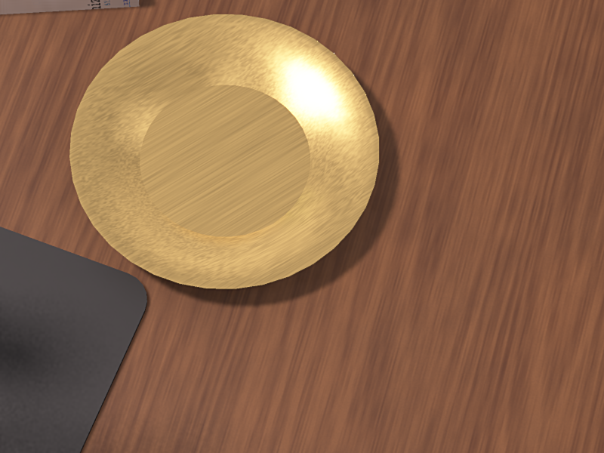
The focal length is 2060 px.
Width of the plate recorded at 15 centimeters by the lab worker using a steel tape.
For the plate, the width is 15 centimeters.
